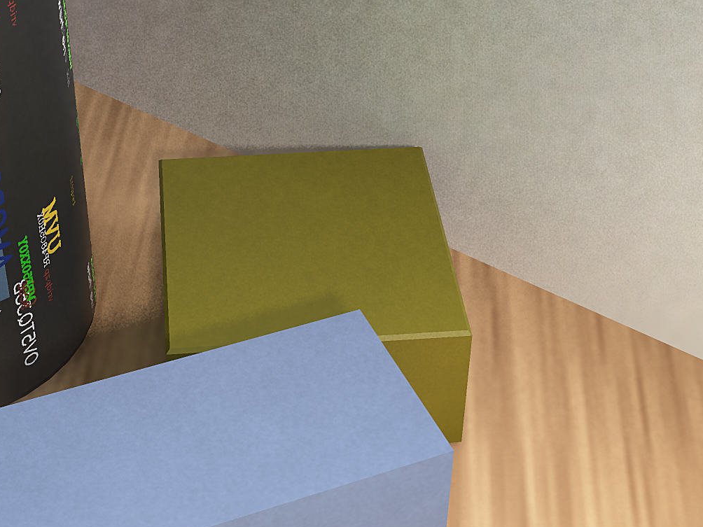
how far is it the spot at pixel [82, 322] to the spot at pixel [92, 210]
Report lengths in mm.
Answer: Approx. 46 mm.
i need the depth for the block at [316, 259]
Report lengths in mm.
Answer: Approx. 274 mm.
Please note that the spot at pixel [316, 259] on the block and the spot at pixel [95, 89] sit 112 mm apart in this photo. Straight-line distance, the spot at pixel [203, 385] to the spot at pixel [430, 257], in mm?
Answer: Approx. 64 mm.
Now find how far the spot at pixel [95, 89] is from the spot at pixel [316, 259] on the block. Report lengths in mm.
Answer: 112 mm.
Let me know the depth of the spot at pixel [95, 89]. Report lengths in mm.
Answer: Approx. 364 mm.
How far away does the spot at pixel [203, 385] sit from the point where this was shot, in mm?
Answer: Approx. 226 mm.
